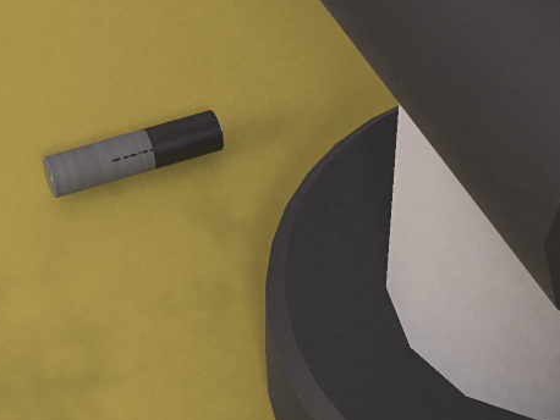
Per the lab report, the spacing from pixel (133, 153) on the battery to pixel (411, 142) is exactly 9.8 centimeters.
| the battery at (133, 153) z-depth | 42.9 centimeters |
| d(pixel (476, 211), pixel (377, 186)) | 6.5 centimeters |
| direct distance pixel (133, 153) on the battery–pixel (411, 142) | 9.8 centimeters |
